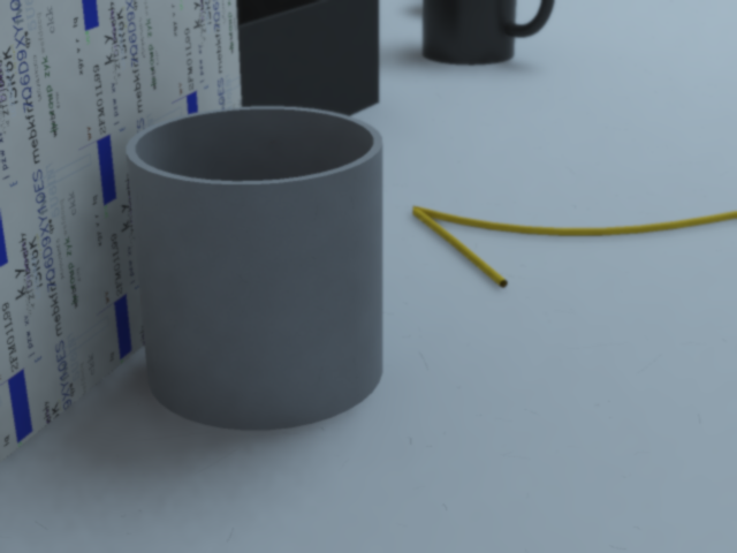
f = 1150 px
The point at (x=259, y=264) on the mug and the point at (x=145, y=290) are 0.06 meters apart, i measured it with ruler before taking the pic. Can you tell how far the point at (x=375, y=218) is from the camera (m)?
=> The point at (x=375, y=218) has a depth from the camera of 0.461 meters.
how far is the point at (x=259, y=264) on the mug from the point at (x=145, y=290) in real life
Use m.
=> In the real scene, the point at (x=259, y=264) on the mug and the point at (x=145, y=290) are separated by 0.06 meters, point to point.
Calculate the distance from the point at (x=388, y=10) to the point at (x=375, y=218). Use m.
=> The straight-line distance between the point at (x=388, y=10) and the point at (x=375, y=218) is 0.807 meters.
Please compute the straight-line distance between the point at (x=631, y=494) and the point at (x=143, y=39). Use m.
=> Measured point to point, the point at (x=631, y=494) and the point at (x=143, y=39) are 0.272 meters apart.
